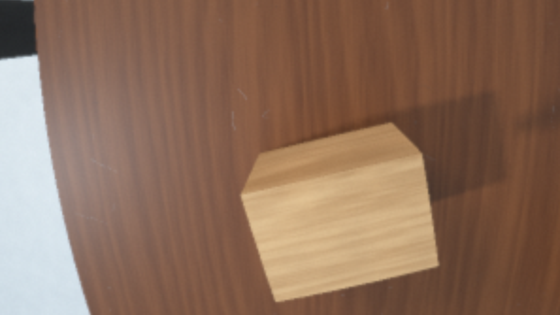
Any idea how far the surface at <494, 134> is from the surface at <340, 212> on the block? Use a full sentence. The straight-line distance between the surface at <340, 212> on the block and the surface at <494, 134> is 12 centimetres.
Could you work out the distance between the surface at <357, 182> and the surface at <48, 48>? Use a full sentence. The straight-line distance between the surface at <357, 182> and the surface at <48, 48> is 20.2 centimetres.
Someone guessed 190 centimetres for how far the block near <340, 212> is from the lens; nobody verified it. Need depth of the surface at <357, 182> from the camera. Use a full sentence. Relative to the camera, the surface at <357, 182> sits at a depth of 17.4 centimetres.
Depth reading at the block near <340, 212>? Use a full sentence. The depth at the block near <340, 212> is 17.8 centimetres.
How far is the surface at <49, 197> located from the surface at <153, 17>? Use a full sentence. The vector from the surface at <49, 197> to the surface at <153, 17> has a length of 92.2 centimetres.
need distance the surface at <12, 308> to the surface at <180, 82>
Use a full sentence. Taking depth into account, the surface at <12, 308> and the surface at <180, 82> are 124.6 centimetres apart.
